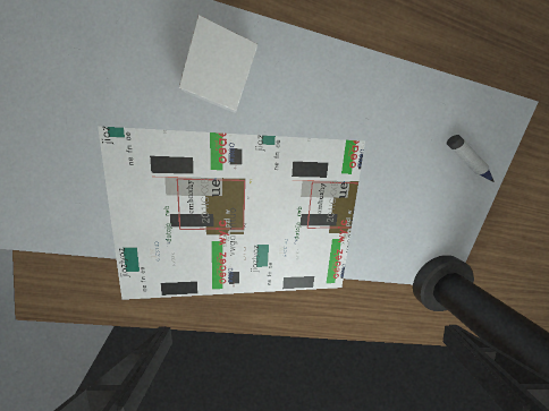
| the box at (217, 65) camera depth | 220 millimeters |
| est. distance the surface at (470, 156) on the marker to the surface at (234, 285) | 350 millimeters |
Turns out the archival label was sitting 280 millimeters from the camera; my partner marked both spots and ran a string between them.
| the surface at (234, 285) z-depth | 335 millimeters |
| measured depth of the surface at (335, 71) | 276 millimeters |
